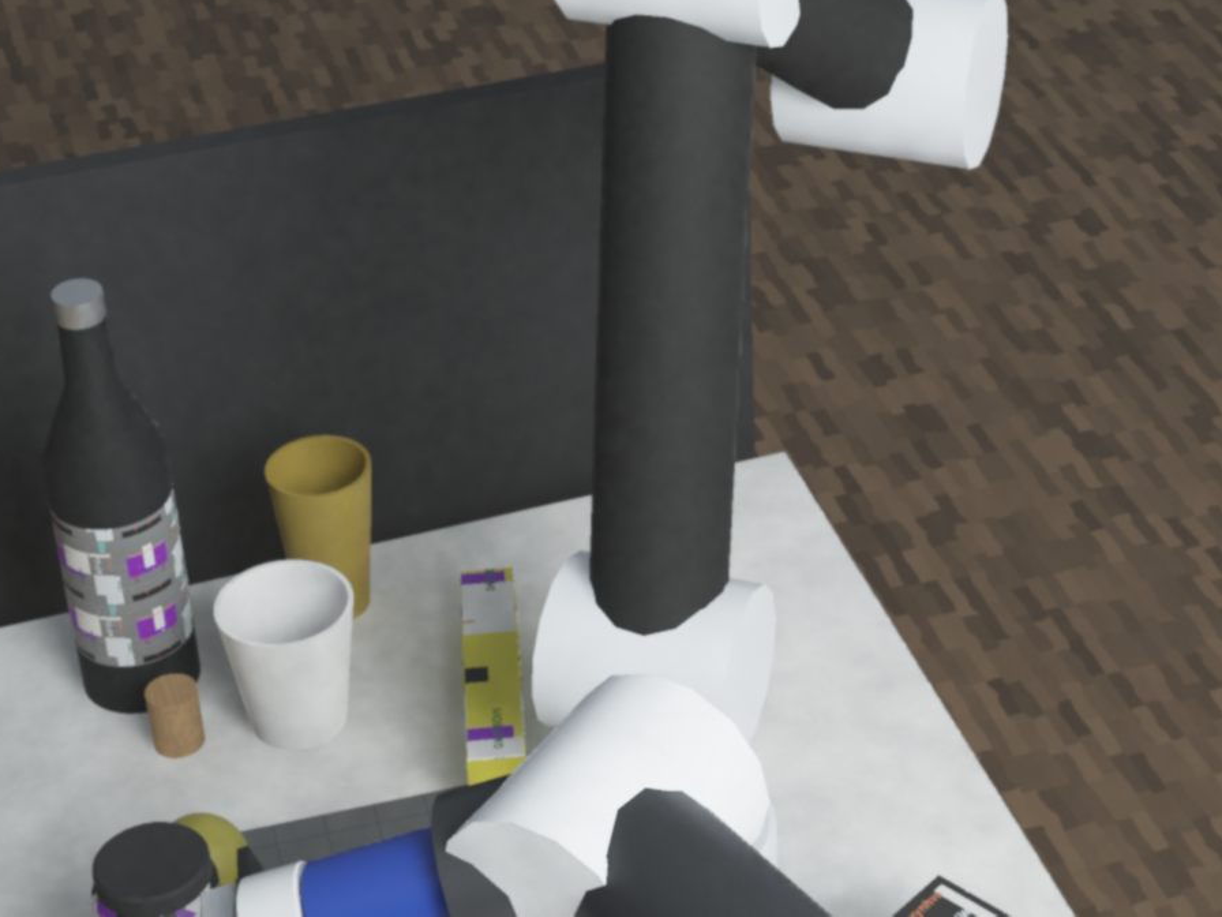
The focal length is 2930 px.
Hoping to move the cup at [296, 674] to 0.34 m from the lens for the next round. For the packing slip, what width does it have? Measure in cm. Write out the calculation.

Distance from the camera ≈ 183.0 cm
Edges: (228, 655), (349, 655)
Apparent span = 349 − 228 = 121 px
Physical span = distance from the camera × apparent span / focal length = 183.0 × 121 / 2930 = 7.6 cm
